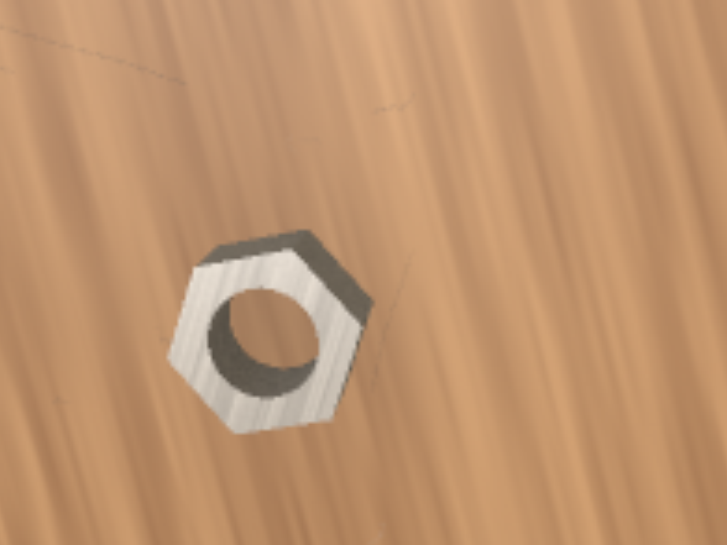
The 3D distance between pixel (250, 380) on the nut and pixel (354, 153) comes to 3.7 centimetres.
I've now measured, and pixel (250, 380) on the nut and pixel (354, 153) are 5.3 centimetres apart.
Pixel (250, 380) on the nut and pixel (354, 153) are 5.3 centimetres apart.
